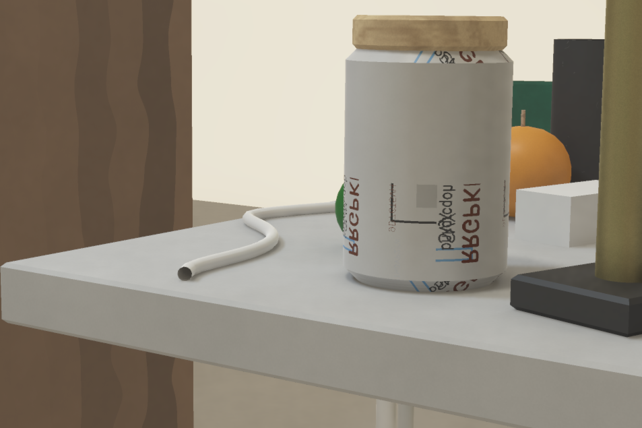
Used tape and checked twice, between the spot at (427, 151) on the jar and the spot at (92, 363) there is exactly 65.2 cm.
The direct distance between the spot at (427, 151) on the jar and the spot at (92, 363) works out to 65.2 cm.
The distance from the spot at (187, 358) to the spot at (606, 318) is 17.7 cm.
